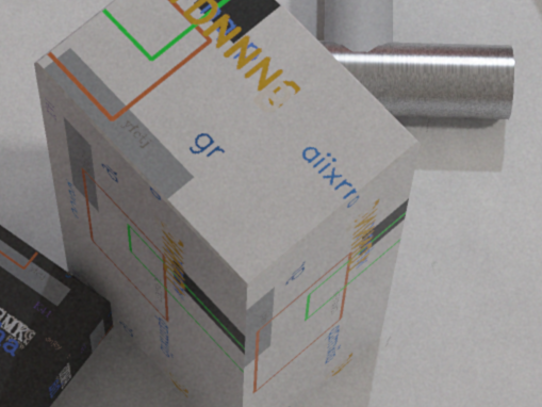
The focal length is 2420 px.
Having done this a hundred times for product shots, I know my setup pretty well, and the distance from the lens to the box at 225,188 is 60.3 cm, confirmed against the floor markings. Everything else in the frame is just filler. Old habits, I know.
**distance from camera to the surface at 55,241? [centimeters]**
Depth: 76.2 cm.

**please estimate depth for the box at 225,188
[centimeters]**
Depth: 60.3 cm.

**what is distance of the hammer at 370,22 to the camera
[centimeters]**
The camera is 76.8 cm from the hammer at 370,22.

